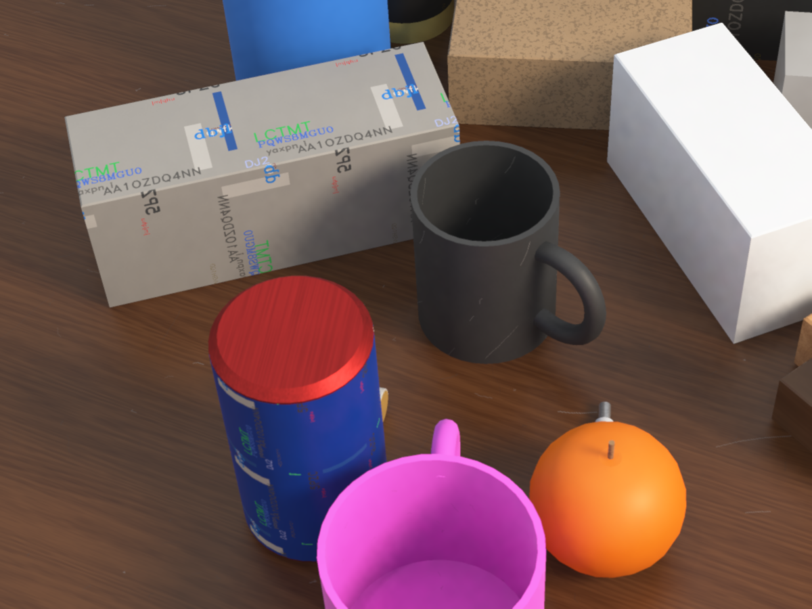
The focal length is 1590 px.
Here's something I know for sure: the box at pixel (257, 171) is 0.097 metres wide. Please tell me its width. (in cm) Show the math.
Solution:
Physical size ~ 9.7 cm (as stated)
So the width is 9.7 cm.
